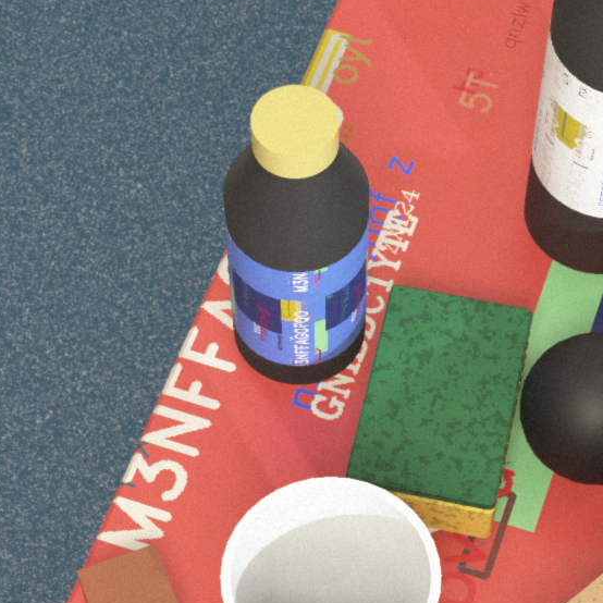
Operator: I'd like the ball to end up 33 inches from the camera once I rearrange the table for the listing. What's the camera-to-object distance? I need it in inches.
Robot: ~28.8 inches
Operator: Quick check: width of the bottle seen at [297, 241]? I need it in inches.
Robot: ~2 inches
